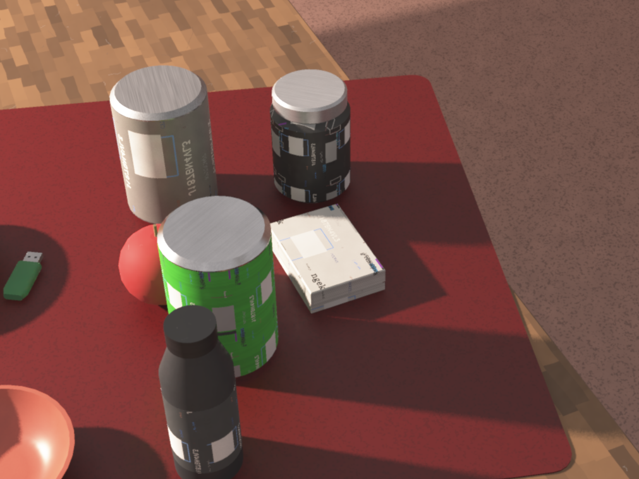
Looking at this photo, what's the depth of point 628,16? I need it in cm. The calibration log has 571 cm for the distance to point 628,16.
571
